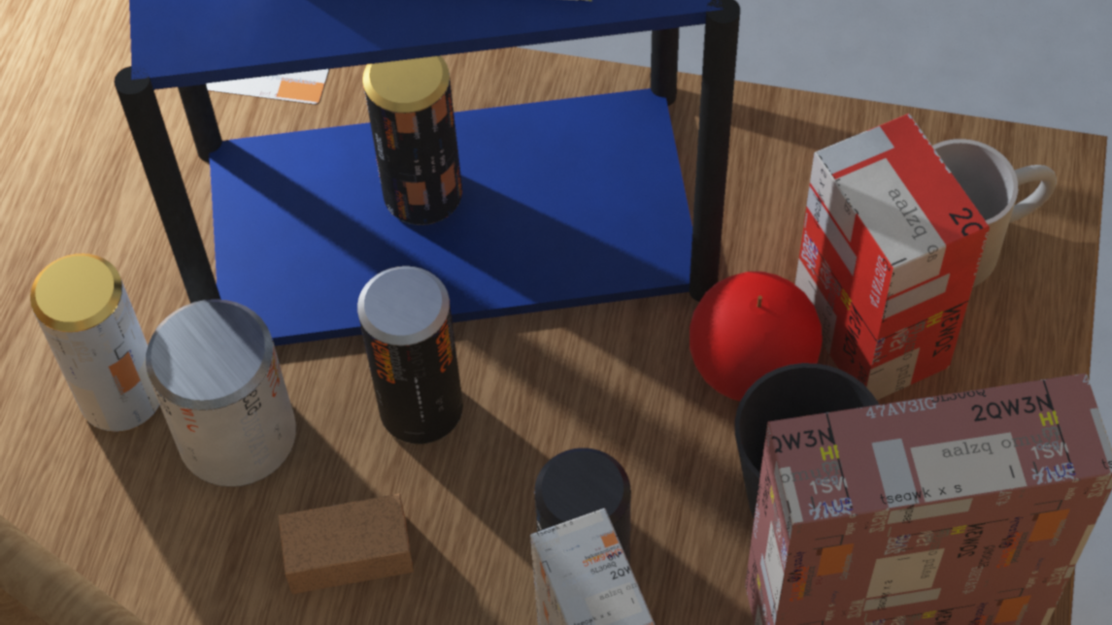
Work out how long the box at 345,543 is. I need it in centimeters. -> 7.4 centimeters
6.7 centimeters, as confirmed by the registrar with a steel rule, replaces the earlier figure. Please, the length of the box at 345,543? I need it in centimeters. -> 6.7 centimeters
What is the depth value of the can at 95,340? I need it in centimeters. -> 106.5 centimeters
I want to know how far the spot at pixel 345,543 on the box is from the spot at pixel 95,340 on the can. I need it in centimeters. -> 17 centimeters
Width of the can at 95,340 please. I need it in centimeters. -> 4.7 centimeters
